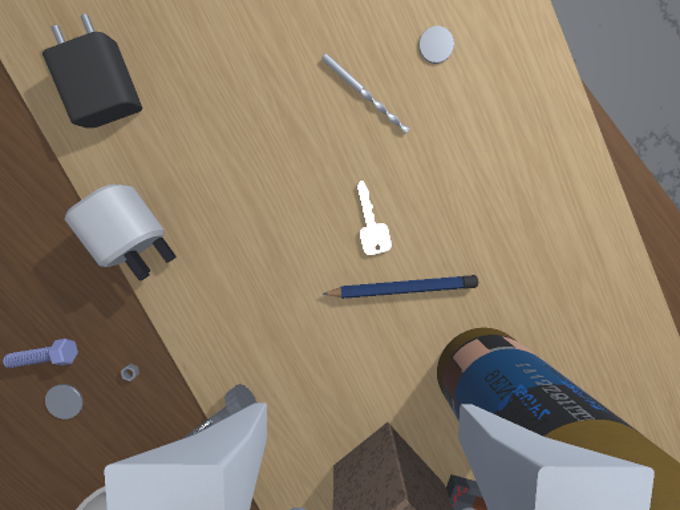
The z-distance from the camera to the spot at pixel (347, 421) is 0.272 m.
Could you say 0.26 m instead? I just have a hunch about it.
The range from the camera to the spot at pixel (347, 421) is 0.272 m.
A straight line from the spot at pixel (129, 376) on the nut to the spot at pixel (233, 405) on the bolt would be 0.082 m long.
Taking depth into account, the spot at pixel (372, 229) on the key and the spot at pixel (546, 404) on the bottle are 0.138 m apart.
